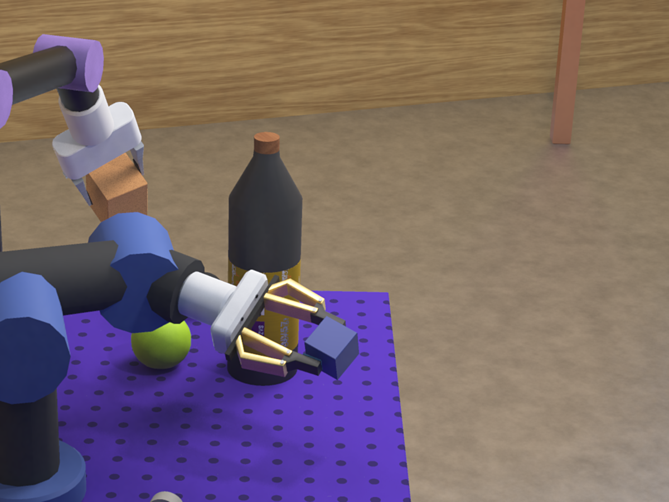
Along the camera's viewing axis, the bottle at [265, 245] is 1.97 m out.
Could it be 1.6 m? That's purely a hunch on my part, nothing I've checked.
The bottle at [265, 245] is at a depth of 1.97 m.
